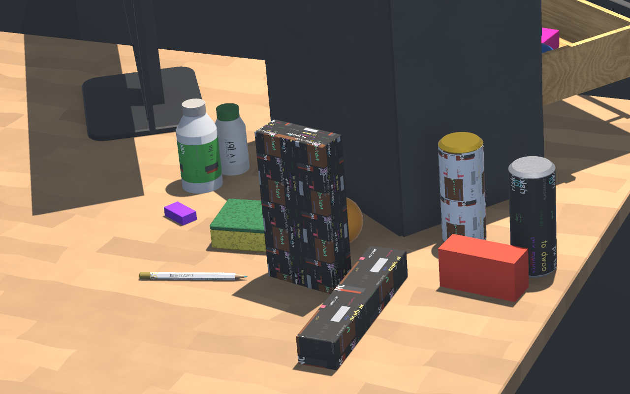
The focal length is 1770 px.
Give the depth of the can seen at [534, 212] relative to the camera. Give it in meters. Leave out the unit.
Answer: 2
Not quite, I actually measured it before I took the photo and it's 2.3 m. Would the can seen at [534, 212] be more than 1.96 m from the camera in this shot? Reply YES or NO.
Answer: YES
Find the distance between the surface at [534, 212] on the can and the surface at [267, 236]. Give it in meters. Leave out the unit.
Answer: 0.36
